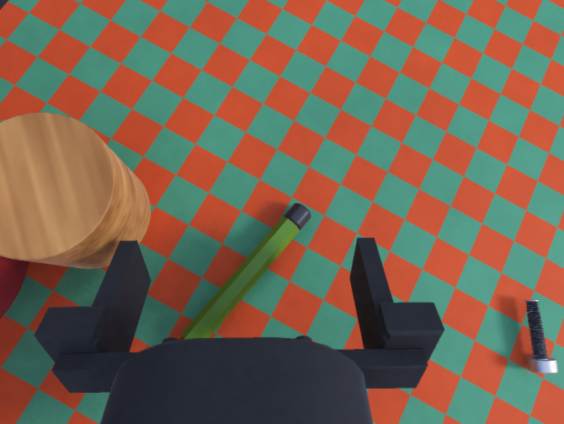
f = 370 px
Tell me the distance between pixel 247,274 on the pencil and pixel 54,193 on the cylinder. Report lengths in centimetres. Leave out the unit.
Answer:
7.9
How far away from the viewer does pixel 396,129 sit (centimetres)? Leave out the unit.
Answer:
19.3
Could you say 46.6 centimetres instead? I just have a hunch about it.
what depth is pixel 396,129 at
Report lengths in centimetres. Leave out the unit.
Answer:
19.3
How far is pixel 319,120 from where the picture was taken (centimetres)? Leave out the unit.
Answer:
19
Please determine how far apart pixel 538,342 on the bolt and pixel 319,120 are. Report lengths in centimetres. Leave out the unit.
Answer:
14.4
